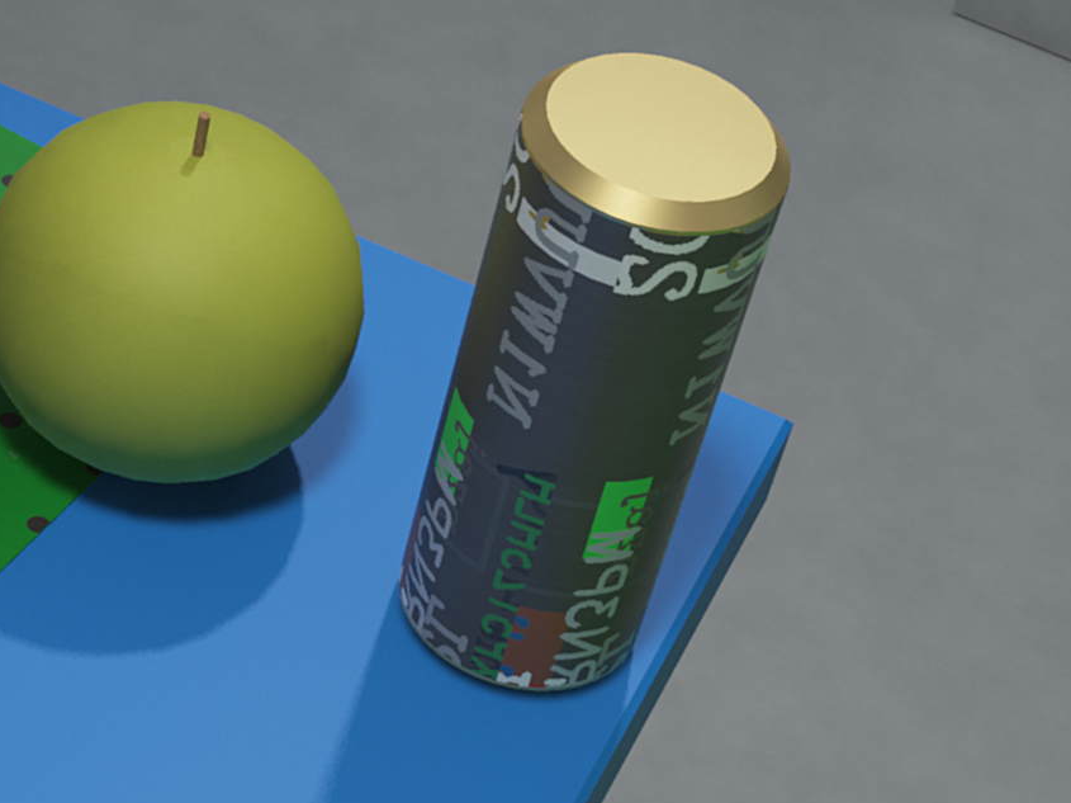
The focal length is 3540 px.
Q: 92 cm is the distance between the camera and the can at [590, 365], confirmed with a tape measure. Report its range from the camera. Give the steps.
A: Depth = 92.0 cm, as given
There's nothing to calculate: the depth is 92.0 cm.
